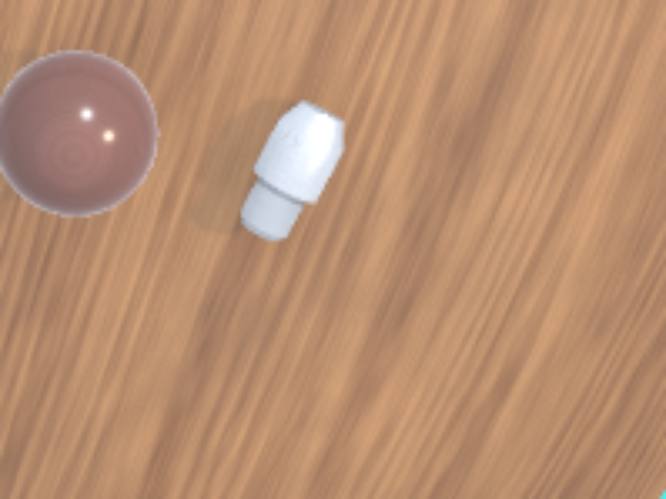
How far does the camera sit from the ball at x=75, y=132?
~20.7cm
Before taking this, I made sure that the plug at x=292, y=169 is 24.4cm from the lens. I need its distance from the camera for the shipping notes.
24.4cm
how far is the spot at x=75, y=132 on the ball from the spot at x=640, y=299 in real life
~18.9cm
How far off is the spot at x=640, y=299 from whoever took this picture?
~30.6cm
